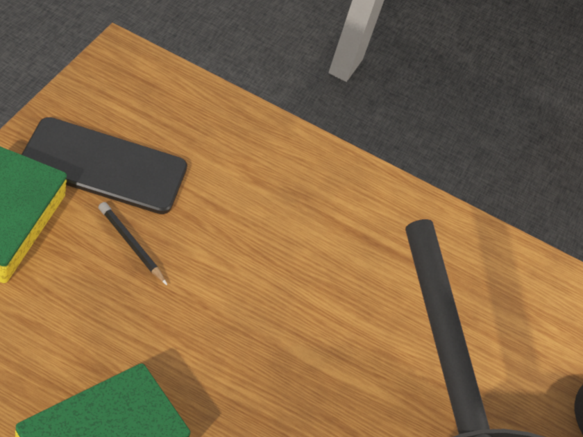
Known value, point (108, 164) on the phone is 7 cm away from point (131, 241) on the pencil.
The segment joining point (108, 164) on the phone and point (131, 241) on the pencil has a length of 7 cm.
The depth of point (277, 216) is 76 cm.
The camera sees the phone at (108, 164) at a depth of 75 cm.
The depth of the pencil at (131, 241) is 71 cm.
